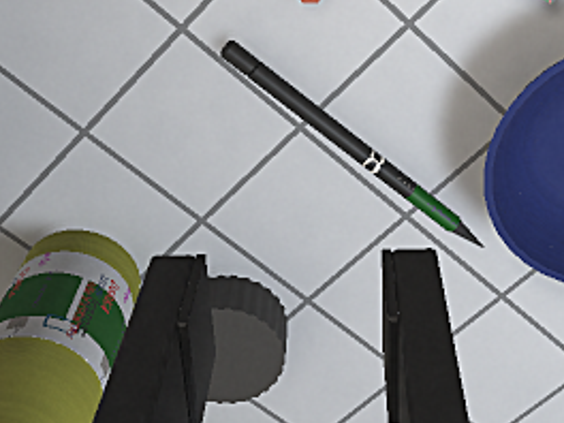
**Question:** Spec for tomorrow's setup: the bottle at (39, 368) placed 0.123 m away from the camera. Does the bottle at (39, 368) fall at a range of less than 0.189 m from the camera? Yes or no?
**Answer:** no

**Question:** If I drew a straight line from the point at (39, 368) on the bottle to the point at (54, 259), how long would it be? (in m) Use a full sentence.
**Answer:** Measured point to point, the point at (39, 368) on the bottle and the point at (54, 259) are 0.057 m apart.

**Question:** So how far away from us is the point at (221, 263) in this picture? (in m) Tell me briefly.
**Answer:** The point at (221, 263) is at a depth of 0.358 m.

